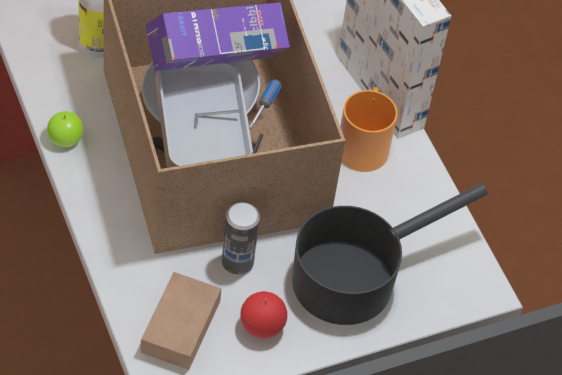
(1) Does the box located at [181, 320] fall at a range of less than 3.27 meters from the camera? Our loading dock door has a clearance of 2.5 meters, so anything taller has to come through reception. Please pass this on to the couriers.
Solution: yes
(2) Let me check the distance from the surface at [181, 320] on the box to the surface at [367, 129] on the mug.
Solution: 0.53 meters
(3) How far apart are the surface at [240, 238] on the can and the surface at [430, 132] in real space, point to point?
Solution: 1.2 meters
